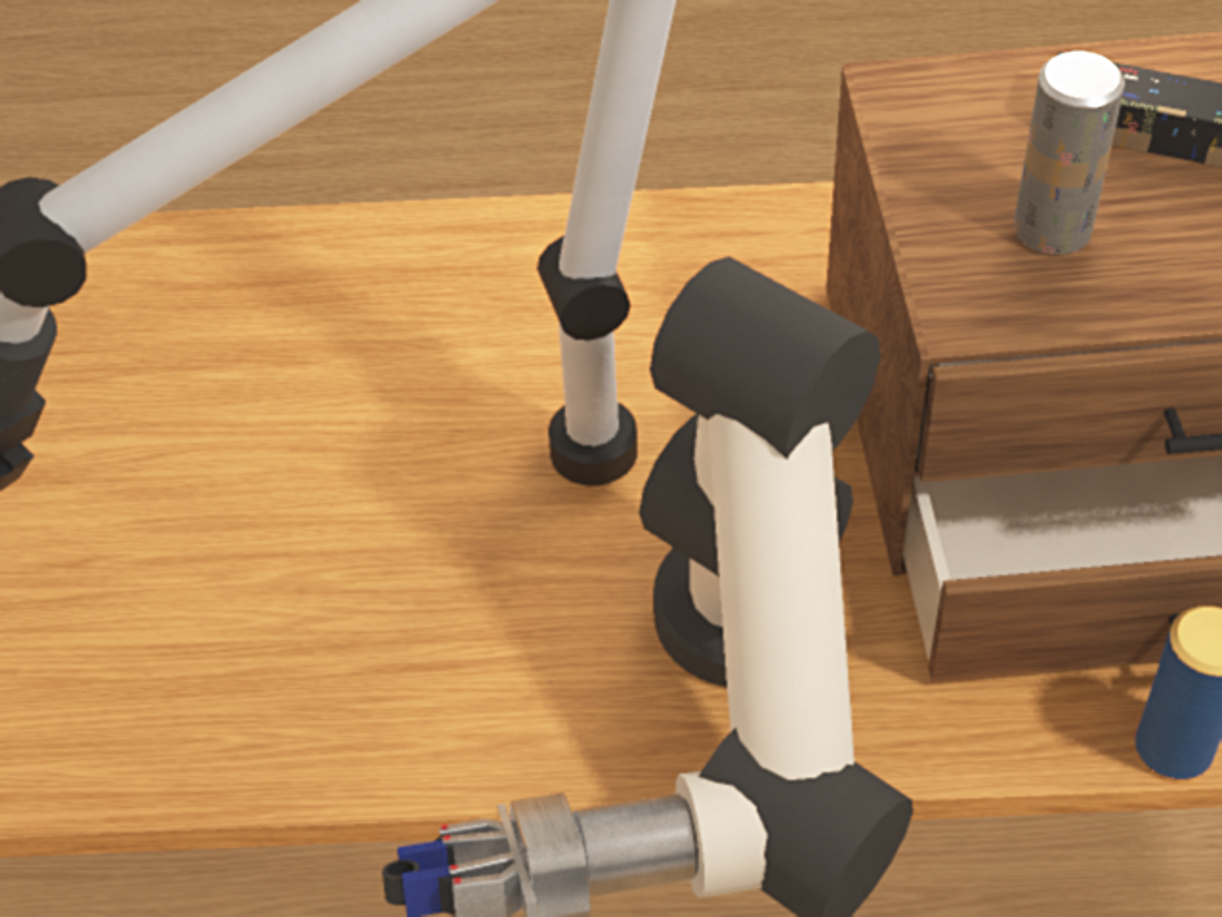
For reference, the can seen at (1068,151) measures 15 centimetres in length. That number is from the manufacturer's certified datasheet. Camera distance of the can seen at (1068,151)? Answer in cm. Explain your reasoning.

Actual span ≈ 15.0 cm (from the question)
Edges: (1047, 253), (1086, 55)
Span in pixels = √((1086 - 1047)² + (253 - 55)²) = 202 px
Focal length ≈ 1870 px
Depth = focal length × actual span / span in pixels = 1870 × 15.0 / 202 = 138.9 cm
